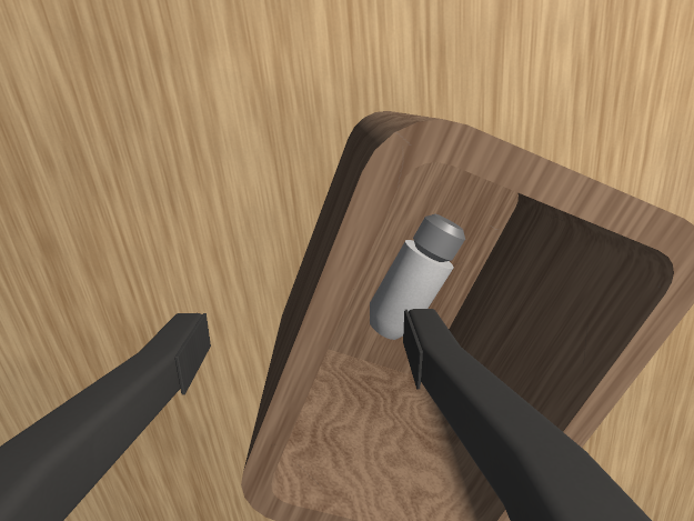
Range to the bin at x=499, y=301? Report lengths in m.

0.146 m

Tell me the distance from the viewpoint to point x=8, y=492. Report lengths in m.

0.063 m

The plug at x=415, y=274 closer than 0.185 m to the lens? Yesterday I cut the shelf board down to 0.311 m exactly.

yes

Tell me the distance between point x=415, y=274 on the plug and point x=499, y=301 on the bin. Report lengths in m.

0.032 m

